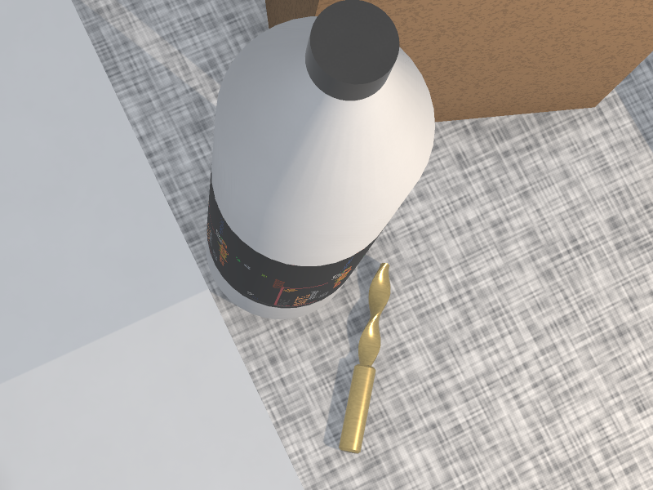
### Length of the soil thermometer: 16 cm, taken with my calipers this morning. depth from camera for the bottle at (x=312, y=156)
41.5 cm.

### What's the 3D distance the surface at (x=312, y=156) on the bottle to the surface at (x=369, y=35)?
5.6 cm.

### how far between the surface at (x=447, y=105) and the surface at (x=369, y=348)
15.2 cm.

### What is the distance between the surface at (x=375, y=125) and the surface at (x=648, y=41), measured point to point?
26.8 cm.

